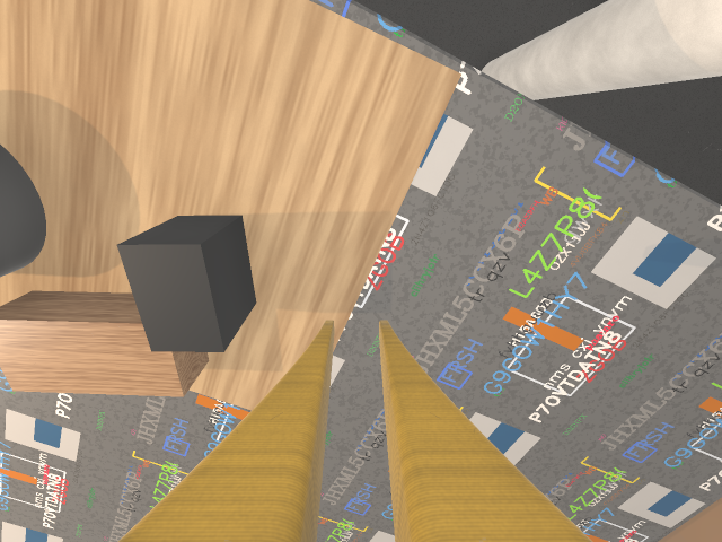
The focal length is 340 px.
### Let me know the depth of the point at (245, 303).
21.9 cm

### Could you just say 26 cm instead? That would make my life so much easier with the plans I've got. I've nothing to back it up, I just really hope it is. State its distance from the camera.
21.9 cm

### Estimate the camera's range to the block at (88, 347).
21.4 cm

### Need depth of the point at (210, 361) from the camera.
26.3 cm

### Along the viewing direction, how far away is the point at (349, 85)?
18.3 cm

